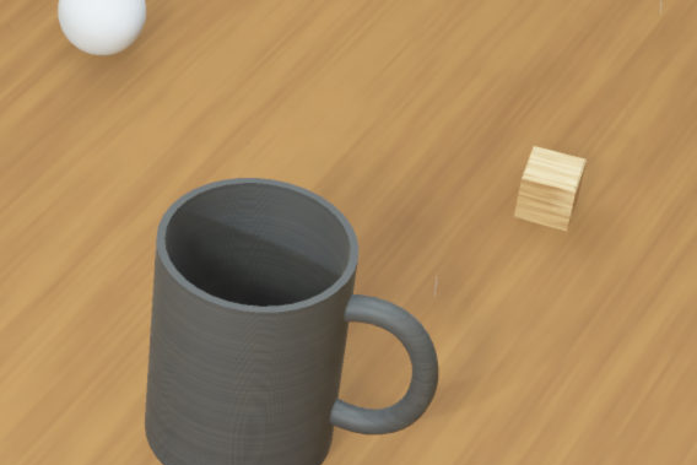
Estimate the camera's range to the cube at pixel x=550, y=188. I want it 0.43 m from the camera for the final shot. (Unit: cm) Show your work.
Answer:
Physical size ≈ 2.4 cm
Endpoints: (522, 181), (578, 195)
Size in the image = √((578 - 522)² + (195 - 181)²) = 58 px
Focal length ≈ 2330 px
Distance from the camera = focal length × physical size / size in the image = 2330 × 2.4 / 58 = 96.4 cm
